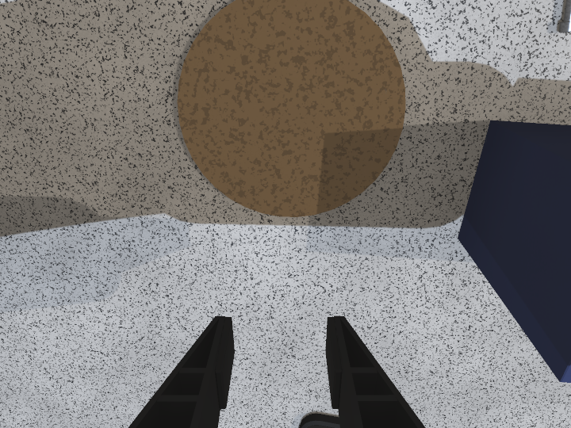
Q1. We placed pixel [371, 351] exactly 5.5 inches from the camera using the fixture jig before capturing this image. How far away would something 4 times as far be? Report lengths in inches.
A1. 22 inches

